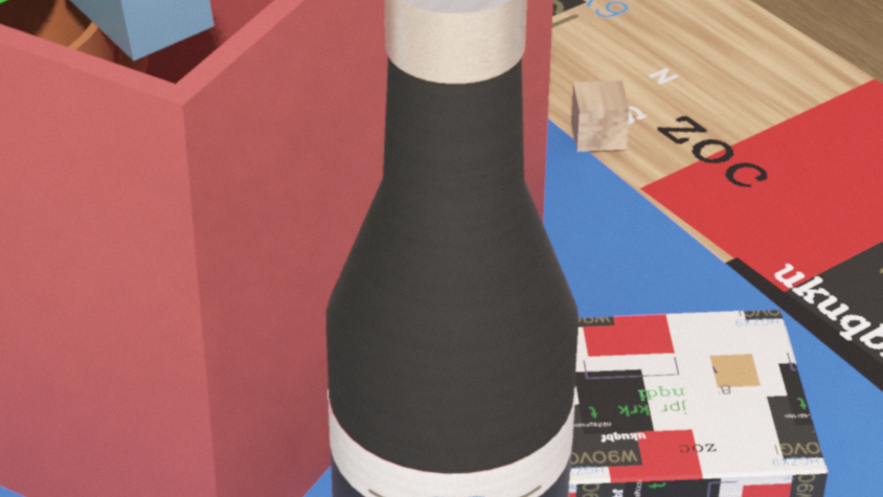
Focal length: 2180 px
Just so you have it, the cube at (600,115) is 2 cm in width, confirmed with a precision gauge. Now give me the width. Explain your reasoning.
Real size ≈ 2.0 cm (given)
Answer: 2.0 cm
